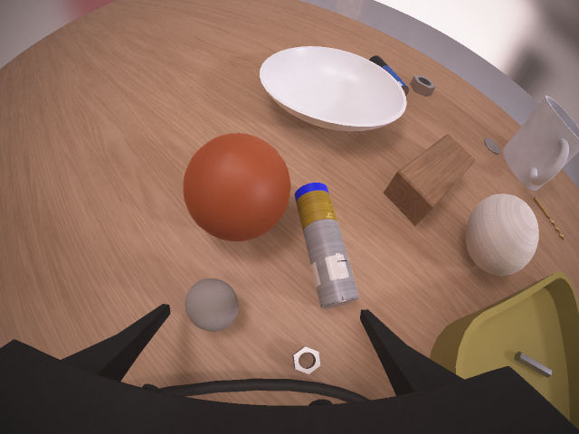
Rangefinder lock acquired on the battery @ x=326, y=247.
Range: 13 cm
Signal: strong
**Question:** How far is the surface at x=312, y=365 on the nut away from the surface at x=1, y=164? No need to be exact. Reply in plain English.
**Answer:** It comes to 36 cm.

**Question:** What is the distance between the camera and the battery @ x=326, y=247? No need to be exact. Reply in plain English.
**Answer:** Depth: 13 cm.

